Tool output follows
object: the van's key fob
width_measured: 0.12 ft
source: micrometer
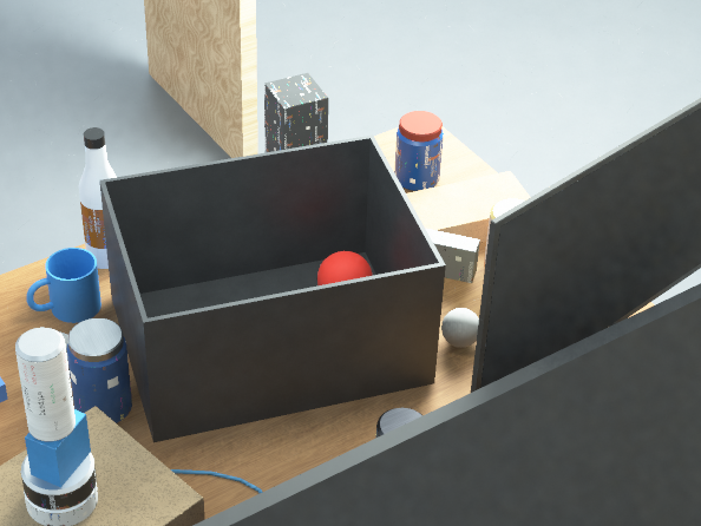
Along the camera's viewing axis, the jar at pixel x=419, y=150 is 7.7 ft out.
